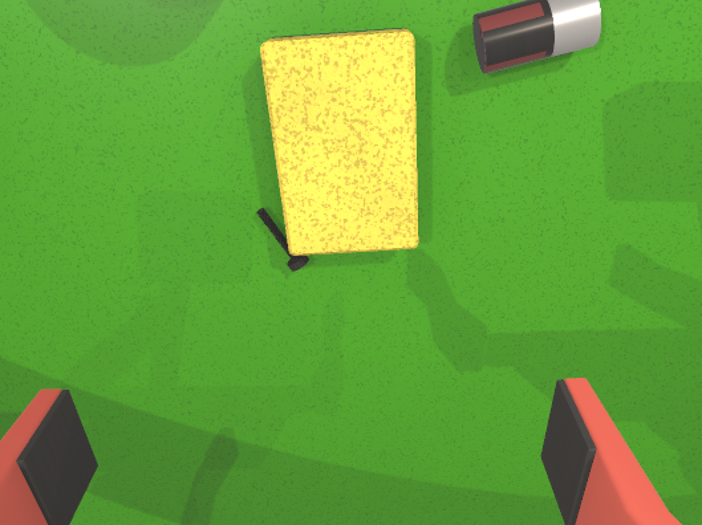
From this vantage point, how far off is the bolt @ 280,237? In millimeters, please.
306 mm

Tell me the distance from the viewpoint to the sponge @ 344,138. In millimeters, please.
262 mm

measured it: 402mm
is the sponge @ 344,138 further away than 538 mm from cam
nope

